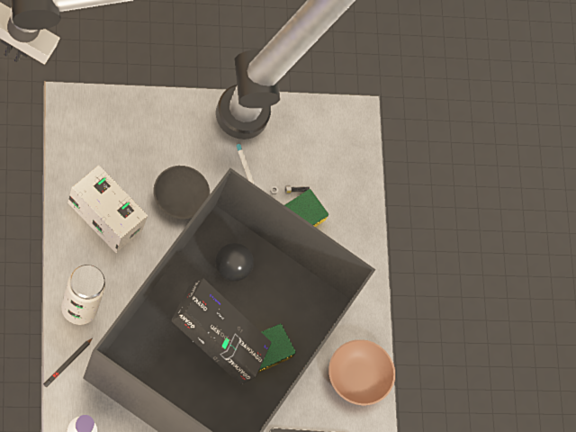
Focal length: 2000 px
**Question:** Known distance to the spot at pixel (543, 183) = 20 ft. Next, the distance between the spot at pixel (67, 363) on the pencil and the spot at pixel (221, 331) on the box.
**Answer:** 1.2 ft.

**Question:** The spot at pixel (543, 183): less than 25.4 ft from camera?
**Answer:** Yes.

